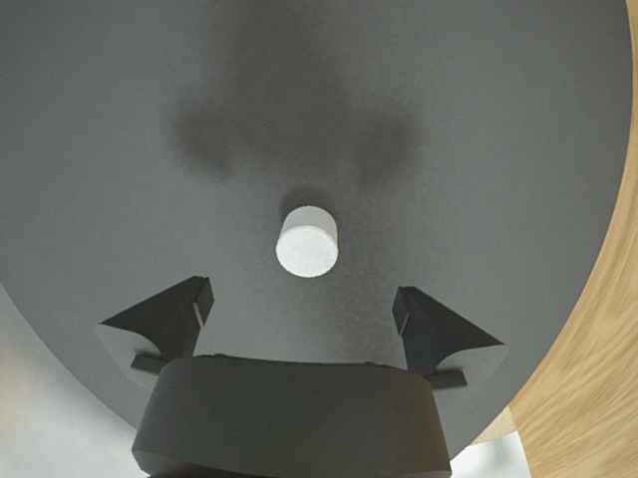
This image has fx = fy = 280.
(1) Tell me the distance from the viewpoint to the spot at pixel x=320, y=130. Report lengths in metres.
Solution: Approx. 0.137 m
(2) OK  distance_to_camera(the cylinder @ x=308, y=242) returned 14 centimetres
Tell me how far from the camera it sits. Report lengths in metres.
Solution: 0.14 m
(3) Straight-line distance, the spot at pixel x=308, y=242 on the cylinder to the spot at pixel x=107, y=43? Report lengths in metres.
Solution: Approx. 0.179 m
